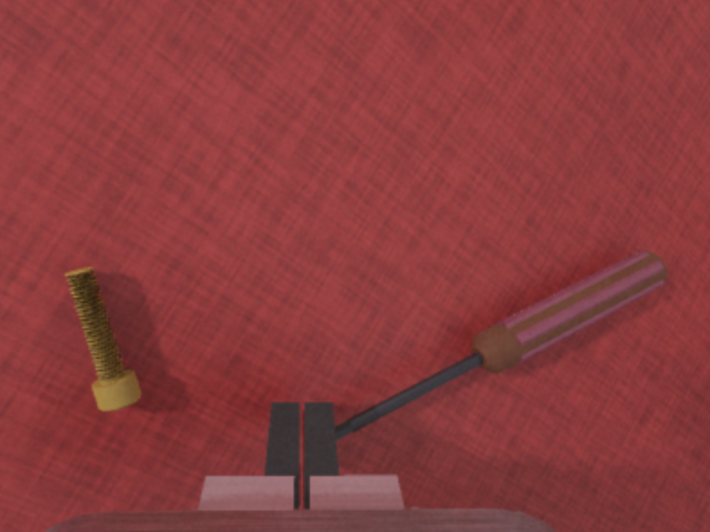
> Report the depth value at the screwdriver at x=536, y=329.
157 mm
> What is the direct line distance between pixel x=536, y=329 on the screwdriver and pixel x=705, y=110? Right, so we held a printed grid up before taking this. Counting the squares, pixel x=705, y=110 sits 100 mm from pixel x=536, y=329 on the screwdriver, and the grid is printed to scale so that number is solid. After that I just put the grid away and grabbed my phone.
100 mm
